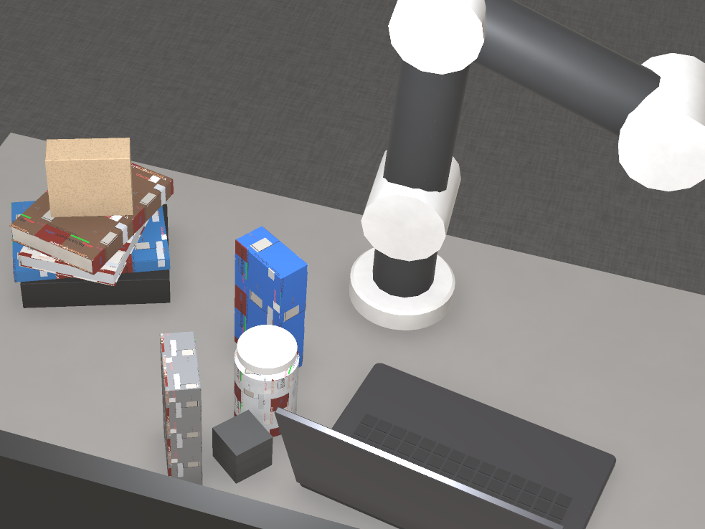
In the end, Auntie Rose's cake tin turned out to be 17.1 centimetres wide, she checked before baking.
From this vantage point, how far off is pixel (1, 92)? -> 347 centimetres
